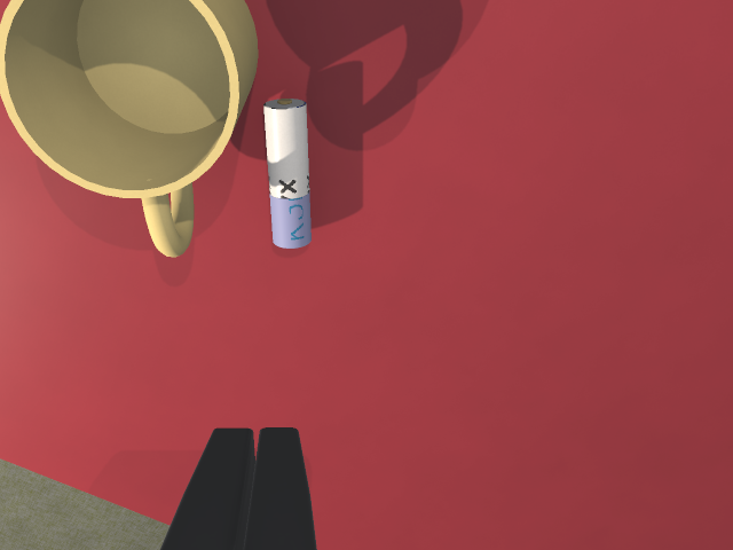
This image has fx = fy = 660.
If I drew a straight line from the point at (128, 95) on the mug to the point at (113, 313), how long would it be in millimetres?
Approx. 115 millimeters.
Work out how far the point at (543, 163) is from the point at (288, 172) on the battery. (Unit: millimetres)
Approx. 119 millimeters.
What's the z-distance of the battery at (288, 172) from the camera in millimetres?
Approx. 288 millimeters.
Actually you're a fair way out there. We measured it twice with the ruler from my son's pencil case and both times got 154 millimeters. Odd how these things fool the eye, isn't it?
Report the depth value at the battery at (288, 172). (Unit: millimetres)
154 millimeters.
